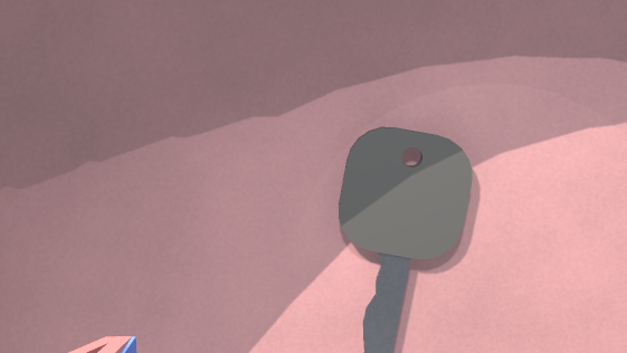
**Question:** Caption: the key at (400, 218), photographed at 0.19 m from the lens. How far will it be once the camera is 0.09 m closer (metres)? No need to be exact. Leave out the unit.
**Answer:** 0.1

